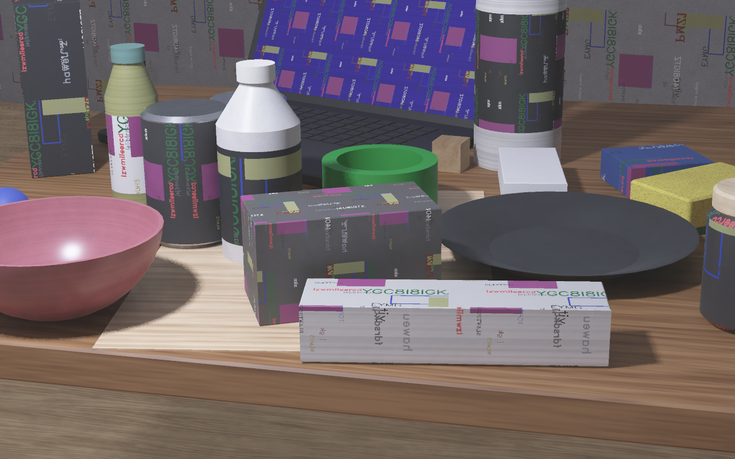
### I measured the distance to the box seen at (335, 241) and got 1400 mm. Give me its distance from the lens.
1400 mm.

